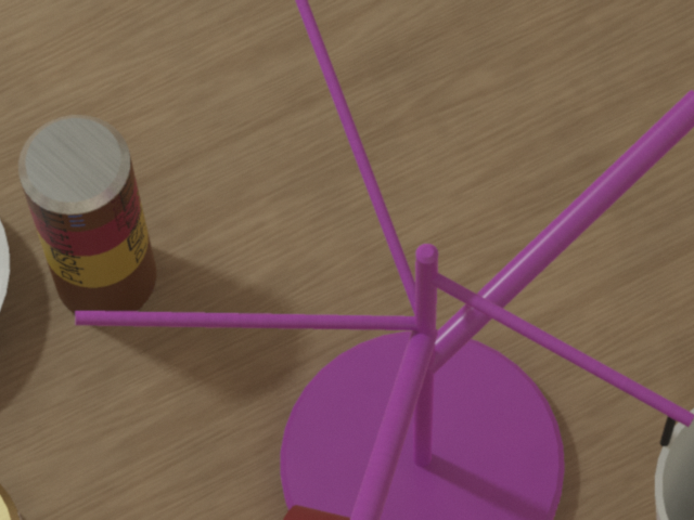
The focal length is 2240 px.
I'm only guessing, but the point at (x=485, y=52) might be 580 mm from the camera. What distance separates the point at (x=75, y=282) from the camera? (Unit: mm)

1117

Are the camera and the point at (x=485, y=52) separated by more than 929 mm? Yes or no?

Yes

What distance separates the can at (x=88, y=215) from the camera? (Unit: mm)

1049

